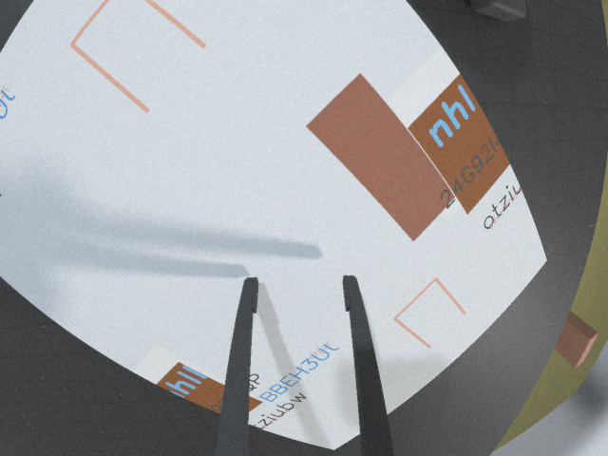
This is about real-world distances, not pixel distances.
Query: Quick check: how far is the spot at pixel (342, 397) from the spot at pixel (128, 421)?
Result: ~137 mm
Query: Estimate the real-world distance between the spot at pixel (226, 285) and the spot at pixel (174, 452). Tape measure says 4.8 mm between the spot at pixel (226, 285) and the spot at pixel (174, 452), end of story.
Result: That 4.8 mm doesn't fit this picture. I'd estimate 154 mm.
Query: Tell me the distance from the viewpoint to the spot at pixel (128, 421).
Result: ~146 mm
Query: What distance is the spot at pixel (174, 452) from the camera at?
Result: ~165 mm
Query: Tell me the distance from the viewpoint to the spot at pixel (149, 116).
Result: ~93 mm
